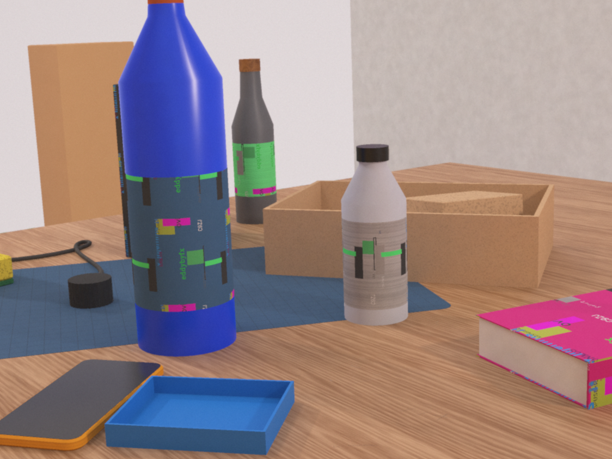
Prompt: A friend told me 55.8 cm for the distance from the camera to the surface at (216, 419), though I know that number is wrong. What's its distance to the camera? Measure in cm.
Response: 67.7 cm.

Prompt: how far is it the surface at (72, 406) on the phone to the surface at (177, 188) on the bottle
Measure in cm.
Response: 19.8 cm.

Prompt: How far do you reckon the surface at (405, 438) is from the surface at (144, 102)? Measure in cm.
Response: 34.2 cm.

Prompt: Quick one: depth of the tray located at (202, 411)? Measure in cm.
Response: 69.1 cm.

